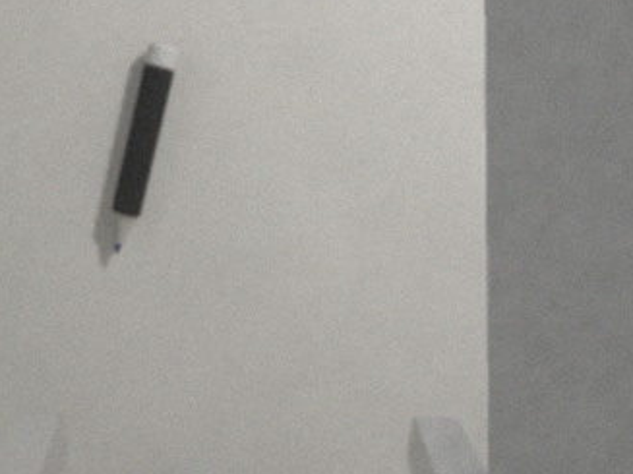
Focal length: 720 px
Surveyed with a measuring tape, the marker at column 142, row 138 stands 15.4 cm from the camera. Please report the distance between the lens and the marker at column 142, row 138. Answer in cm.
15.4
